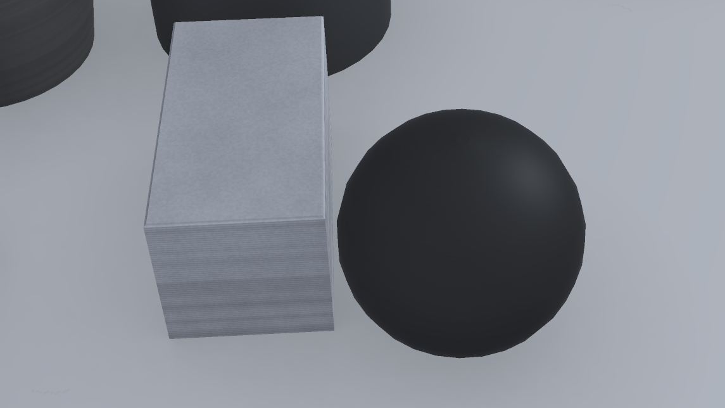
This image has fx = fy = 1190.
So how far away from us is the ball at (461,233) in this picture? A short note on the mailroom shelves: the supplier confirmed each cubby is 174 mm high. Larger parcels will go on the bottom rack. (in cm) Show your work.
Real size ≈ 5.4 cm
Edge pixels: (337, 233), (584, 233)
Size in pixels = 584 - 337 = 247 px
Depth = focal length · real size / size in pixels = 1190 · 5.4 / 247 = 26.0 cm
